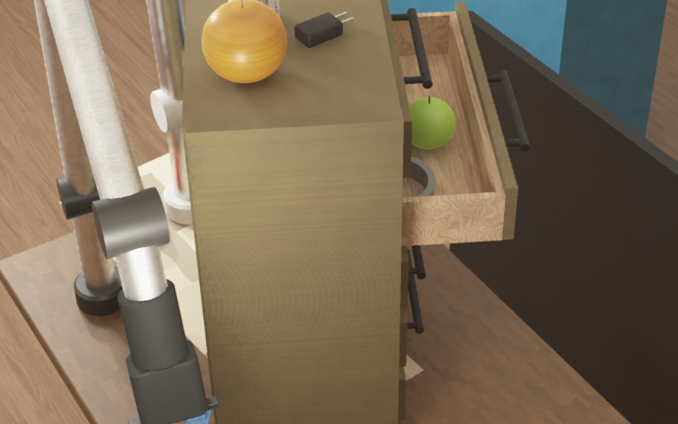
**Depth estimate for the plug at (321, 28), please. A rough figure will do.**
1.3 meters

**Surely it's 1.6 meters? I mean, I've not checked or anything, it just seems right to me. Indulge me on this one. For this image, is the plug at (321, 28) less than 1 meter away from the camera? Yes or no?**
No

